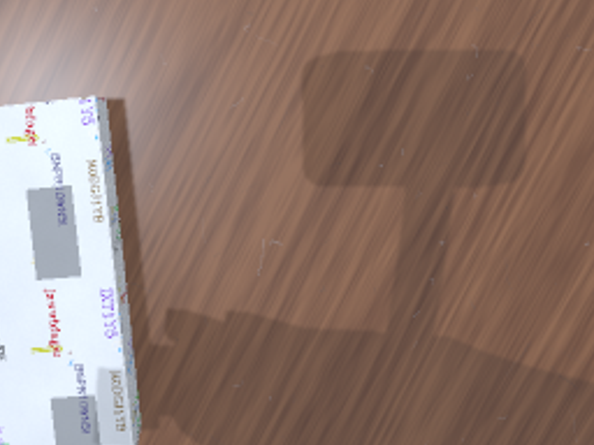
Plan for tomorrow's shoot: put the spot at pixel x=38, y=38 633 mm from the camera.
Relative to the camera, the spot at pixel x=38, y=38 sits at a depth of 251 mm.
